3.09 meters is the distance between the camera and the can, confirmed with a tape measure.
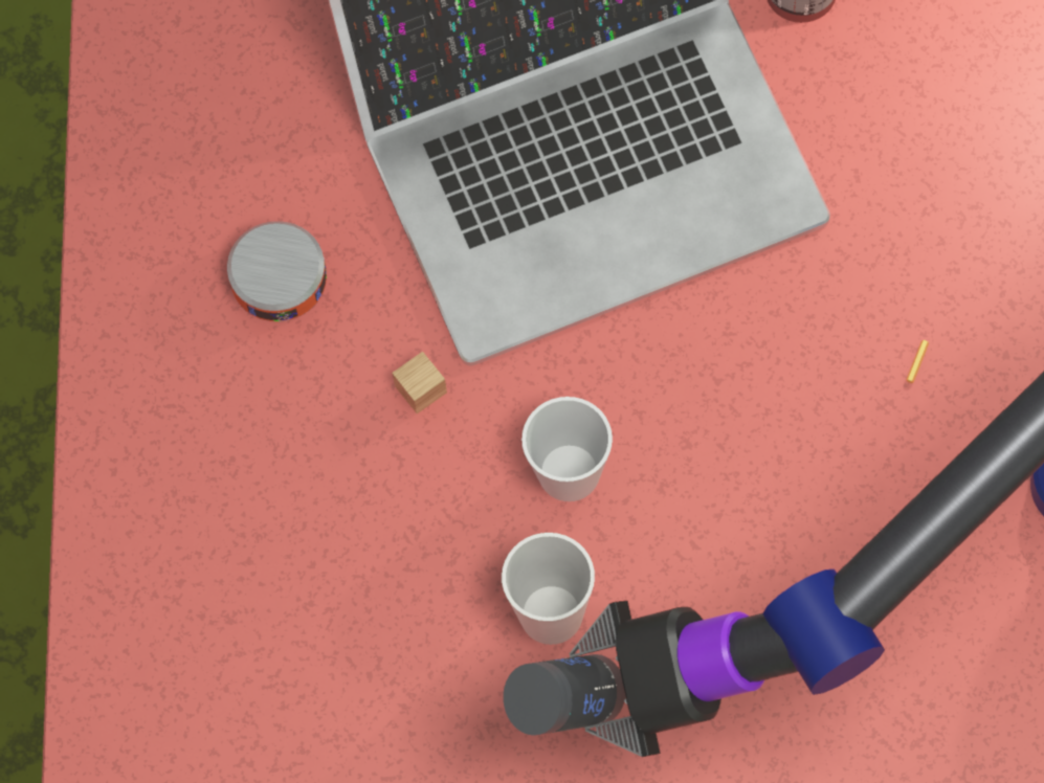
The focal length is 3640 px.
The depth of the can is 3.09 meters.
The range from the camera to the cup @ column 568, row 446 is 3.07 meters.
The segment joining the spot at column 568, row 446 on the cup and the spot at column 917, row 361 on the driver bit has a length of 0.31 meters.
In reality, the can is 0.08 meters wide.
